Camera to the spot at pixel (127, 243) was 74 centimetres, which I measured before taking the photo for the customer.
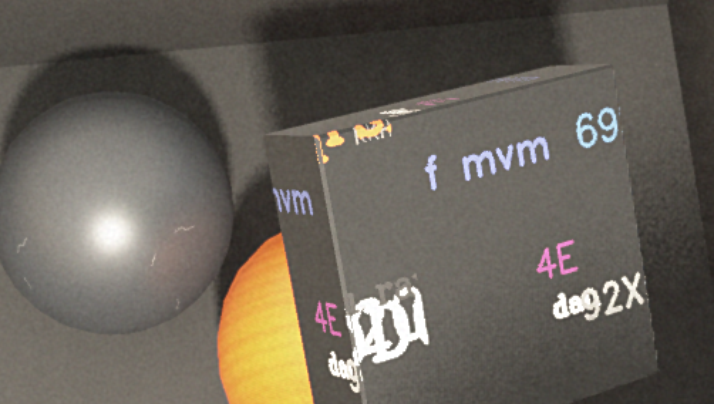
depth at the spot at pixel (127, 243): 74 centimetres
